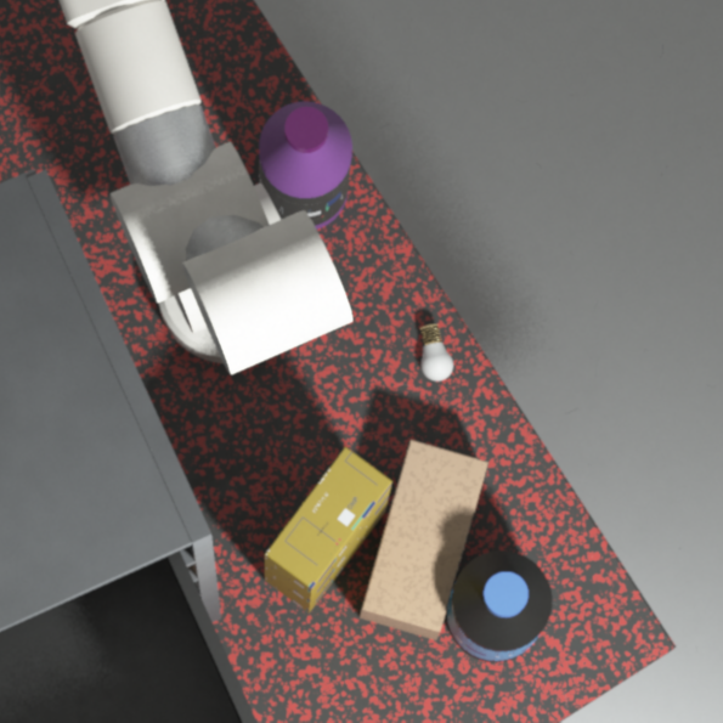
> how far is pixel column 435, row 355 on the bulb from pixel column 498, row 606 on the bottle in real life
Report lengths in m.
Approx. 0.23 m.
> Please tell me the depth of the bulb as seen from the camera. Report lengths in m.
Approx. 2.87 m.
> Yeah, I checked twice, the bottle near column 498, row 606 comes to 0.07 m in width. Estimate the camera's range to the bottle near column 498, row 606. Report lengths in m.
Approx. 2.76 m.
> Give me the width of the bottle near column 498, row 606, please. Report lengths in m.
0.07 m.
